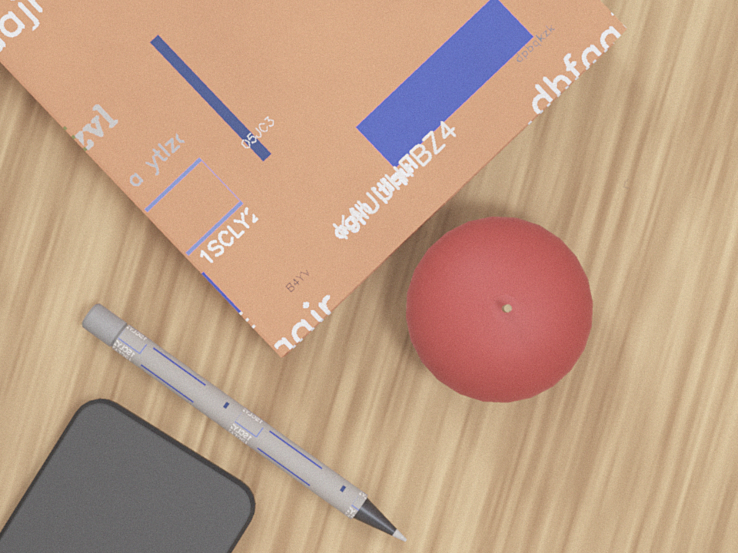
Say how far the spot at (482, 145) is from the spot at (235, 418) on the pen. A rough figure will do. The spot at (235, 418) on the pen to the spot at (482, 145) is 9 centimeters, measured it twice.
9 centimeters
